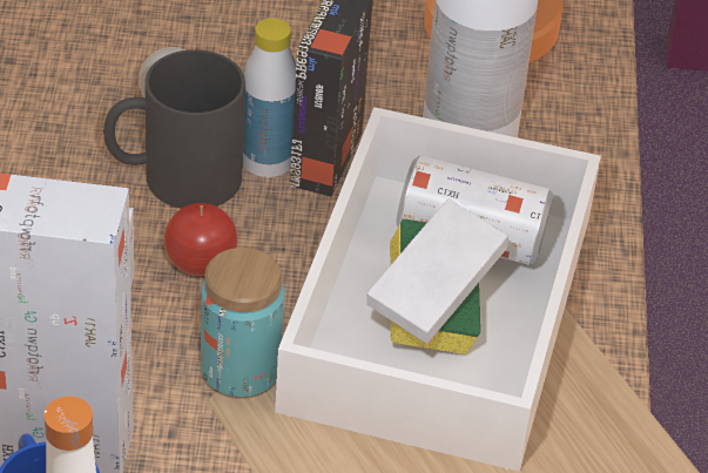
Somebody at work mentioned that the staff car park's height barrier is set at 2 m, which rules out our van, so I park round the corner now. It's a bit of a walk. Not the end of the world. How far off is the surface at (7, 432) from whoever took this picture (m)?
1.68 m
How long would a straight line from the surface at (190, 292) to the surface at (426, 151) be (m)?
0.25 m
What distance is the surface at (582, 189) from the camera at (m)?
1.87 m
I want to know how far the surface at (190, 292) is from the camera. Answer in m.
1.86 m
